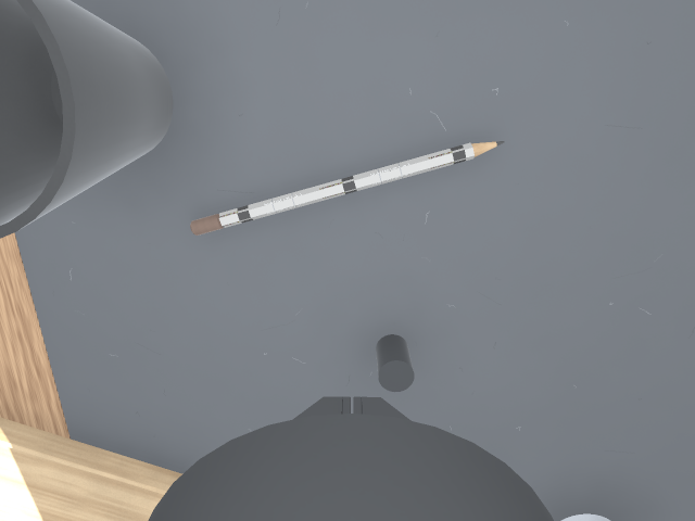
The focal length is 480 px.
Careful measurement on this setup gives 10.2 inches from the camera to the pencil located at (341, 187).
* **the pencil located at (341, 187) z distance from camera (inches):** 10.2
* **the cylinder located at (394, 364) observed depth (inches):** 10.5
